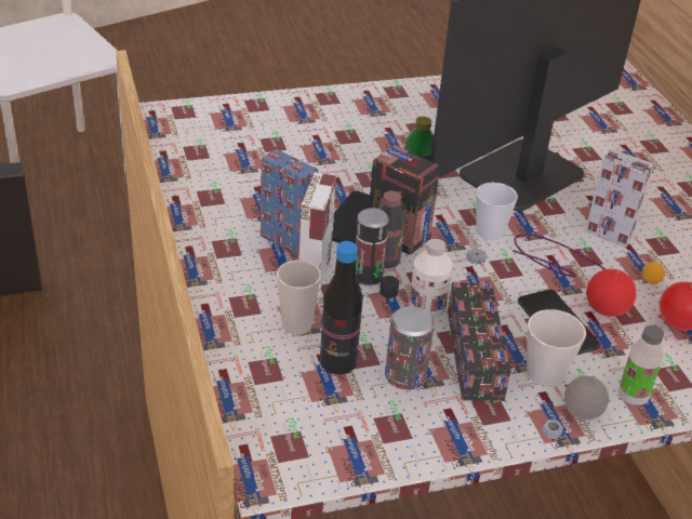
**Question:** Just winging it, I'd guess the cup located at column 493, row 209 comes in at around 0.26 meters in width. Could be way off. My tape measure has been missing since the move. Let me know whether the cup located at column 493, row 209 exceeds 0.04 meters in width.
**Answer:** yes

